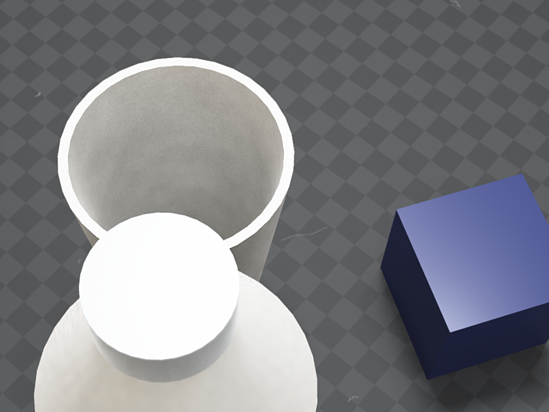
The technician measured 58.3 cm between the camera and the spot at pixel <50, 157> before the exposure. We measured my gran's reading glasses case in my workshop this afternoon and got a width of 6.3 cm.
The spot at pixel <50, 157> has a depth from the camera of 58.3 cm.
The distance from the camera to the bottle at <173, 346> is 25.5 cm.
